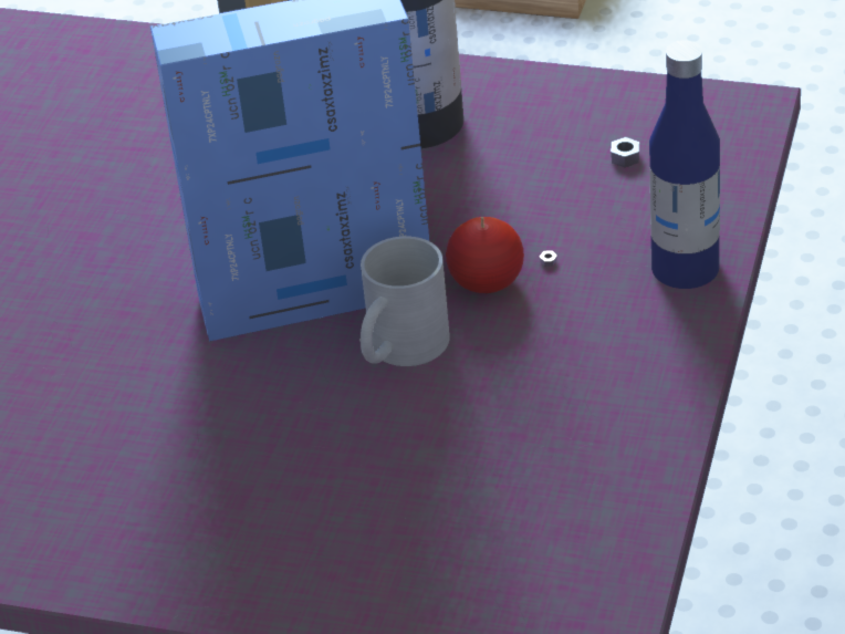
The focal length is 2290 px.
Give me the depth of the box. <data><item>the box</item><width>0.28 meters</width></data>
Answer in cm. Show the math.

True size = 28.0 cm (from the question)
Edge pixels: (178, 183), (419, 140)
Apparent size = sqrt((419 - 178)^2 + (183 - 140)^2) = 245 px
Depth = focal length * true size / apparent size = 2290 * 28.0 / 245 = 261.7 cm
